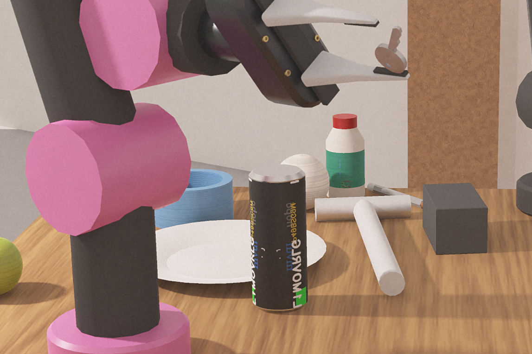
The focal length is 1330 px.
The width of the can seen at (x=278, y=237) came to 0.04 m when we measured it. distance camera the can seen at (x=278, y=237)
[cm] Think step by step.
Physical size: about 4.0 cm (from the question)
Edge pixels: (250, 239), (306, 238)
Apparent size = sqrt((306 - 250)^2 + (239 - 238)^2) = 56 px
Distance = focal length * physical size / apparent size = 1330 * 4.0 / 56 = 95.0 cm
